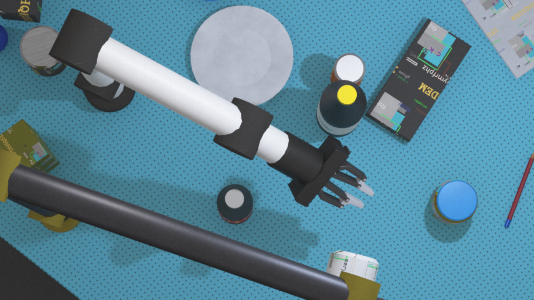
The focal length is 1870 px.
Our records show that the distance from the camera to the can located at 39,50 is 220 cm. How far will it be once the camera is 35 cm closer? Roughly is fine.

That would be 185 cm.

